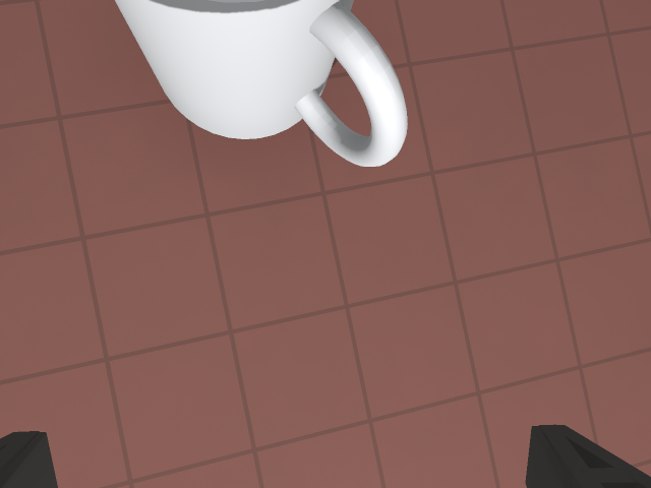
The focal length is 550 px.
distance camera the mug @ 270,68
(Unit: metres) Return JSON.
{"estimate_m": 0.149}
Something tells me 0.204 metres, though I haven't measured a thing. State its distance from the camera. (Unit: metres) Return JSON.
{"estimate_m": 0.149}
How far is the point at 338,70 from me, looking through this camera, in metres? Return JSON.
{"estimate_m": 0.228}
